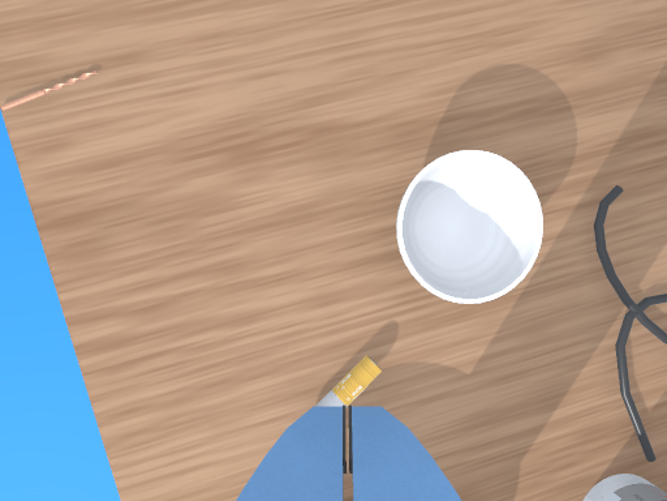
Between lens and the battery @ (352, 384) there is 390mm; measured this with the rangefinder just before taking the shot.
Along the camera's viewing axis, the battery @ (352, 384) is 390mm out.
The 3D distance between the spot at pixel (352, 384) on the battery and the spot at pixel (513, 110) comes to 236mm.
